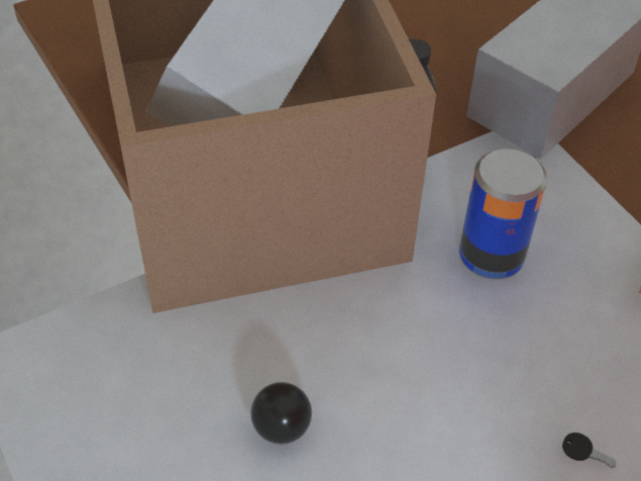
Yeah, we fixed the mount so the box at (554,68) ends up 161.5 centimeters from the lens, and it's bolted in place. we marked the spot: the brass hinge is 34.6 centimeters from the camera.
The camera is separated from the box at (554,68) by 161.5 centimeters.
